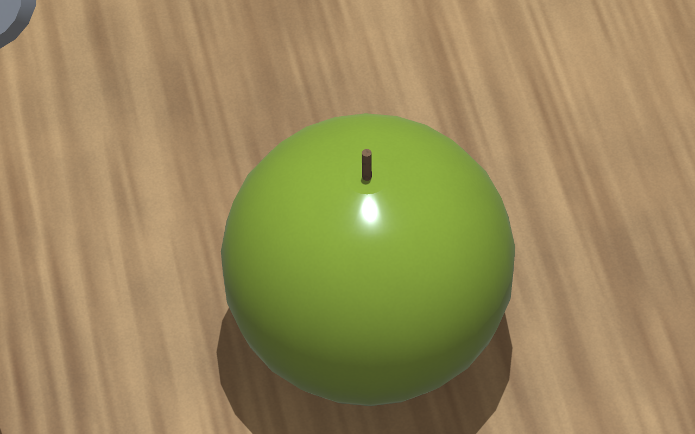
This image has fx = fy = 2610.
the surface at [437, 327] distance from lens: 68 cm
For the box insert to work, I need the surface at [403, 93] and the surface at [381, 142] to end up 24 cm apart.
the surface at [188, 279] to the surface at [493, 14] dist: 13 cm
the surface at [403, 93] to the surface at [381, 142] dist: 10 cm
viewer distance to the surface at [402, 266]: 67 cm
